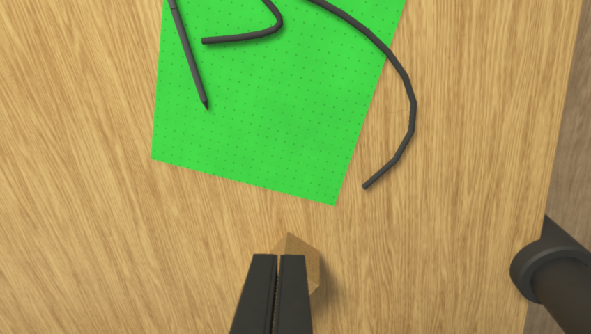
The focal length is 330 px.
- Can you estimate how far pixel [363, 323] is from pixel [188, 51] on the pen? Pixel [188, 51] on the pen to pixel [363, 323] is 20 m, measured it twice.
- That 20 m doesn't fit this picture. I'd estimate 0.423 m.
